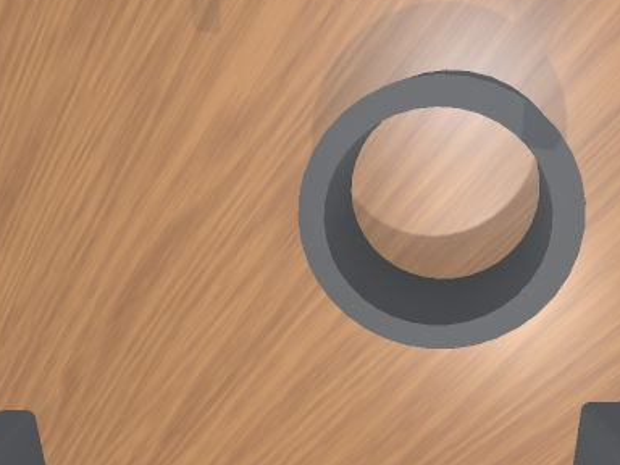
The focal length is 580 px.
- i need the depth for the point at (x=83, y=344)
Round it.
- The point at (x=83, y=344) is at a depth of 32 cm.
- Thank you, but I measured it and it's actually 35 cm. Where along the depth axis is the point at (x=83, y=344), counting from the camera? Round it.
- The distance from the camera to the point at (x=83, y=344) is 35 cm.
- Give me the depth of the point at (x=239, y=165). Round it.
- The depth of the point at (x=239, y=165) is 29 cm.
